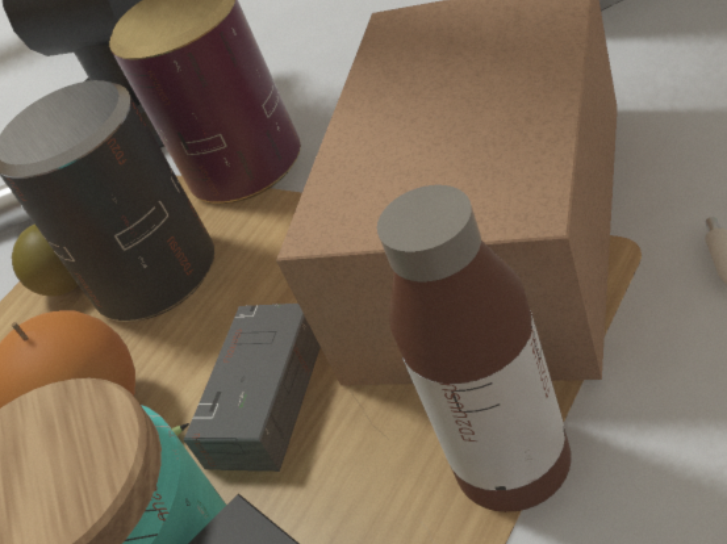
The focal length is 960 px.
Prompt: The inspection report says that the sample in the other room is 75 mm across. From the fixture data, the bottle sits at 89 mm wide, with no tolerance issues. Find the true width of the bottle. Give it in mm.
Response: 89 mm

